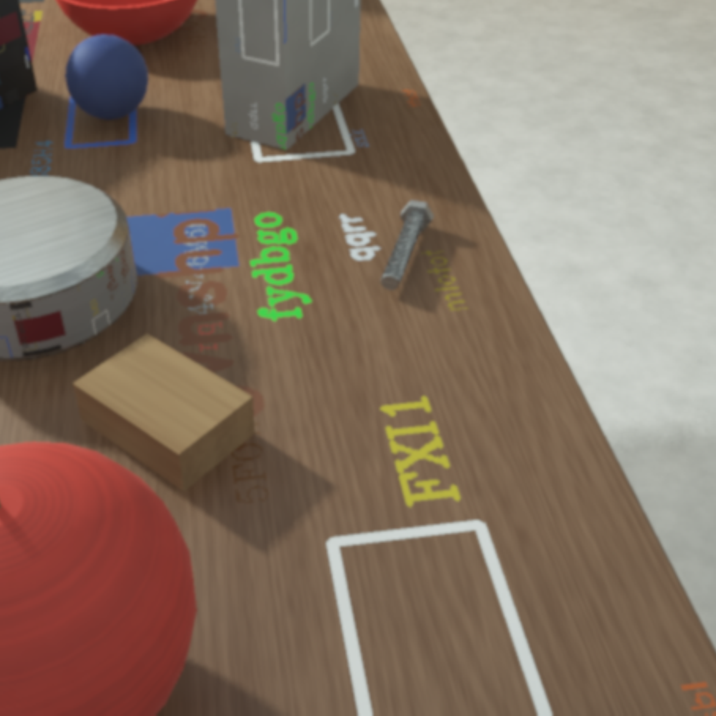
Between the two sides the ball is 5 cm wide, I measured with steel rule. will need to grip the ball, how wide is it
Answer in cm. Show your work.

Physical size = 5.0 cm, as given
There's nothing to calculate: the width is 5.0 cm.
